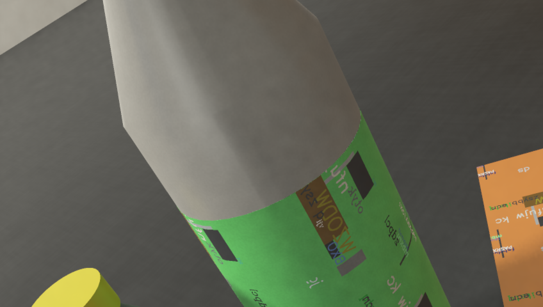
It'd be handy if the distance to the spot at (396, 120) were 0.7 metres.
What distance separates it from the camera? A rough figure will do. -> roughly 0.52 metres
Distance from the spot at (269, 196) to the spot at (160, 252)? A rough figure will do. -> roughly 0.34 metres
